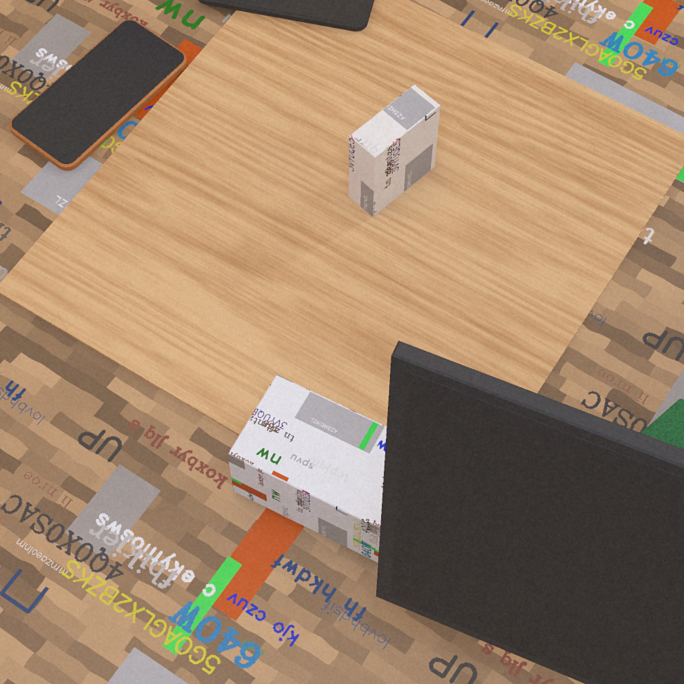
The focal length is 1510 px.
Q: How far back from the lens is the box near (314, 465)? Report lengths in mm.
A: 1024 millimetres
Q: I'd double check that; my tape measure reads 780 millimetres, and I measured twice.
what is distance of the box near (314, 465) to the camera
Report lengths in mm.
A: 780 millimetres
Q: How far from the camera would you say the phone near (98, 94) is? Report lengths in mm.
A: 950 millimetres
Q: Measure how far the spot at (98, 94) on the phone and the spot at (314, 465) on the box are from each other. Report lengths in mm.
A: 311 millimetres
